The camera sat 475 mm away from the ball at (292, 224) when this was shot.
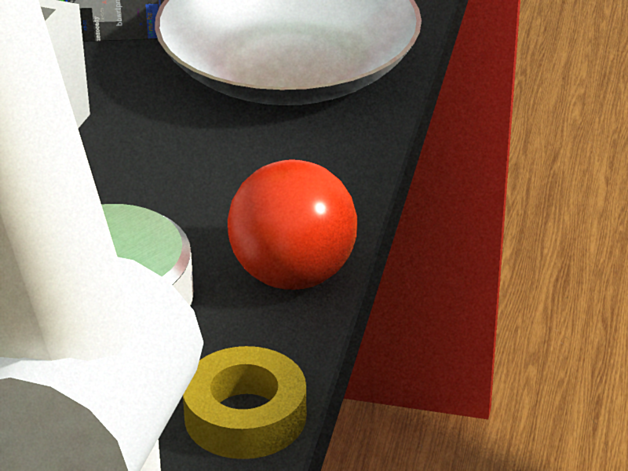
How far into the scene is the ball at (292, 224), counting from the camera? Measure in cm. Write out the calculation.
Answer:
Distance = 47.5 cm, as given
So the depth is 47.5 cm.
